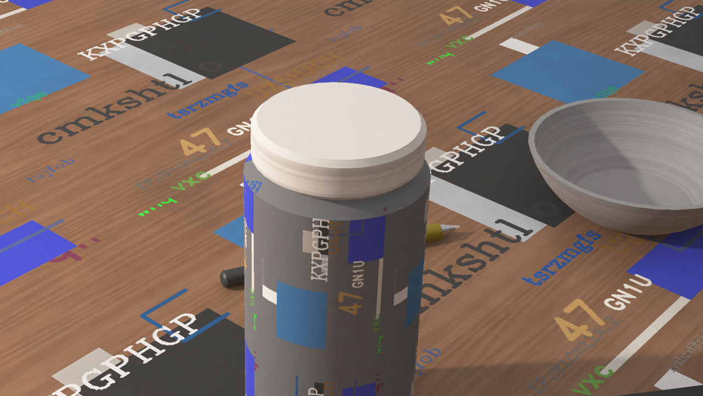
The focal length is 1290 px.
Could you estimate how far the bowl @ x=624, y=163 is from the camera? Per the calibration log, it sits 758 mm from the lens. 758 mm
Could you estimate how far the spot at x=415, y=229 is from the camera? 486 mm
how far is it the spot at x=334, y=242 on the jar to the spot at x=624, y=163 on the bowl 335 mm
